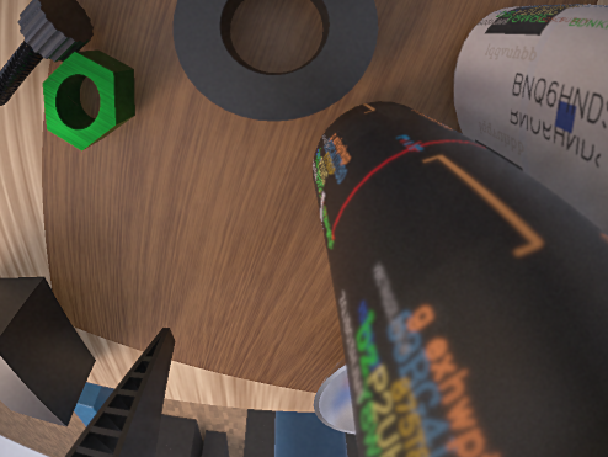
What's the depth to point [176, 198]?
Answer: 12.8cm
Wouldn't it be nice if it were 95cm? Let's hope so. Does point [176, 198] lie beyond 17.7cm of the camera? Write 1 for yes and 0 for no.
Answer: 0
